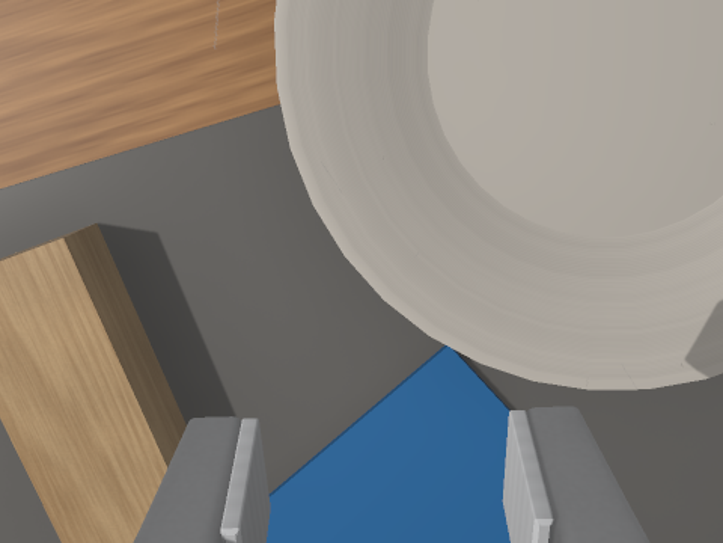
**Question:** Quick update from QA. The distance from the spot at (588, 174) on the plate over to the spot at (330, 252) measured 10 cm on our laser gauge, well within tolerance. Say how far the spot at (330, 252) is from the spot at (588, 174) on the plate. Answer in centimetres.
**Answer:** 10cm

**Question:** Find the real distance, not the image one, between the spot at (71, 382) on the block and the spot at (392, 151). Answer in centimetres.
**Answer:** roughly 14cm

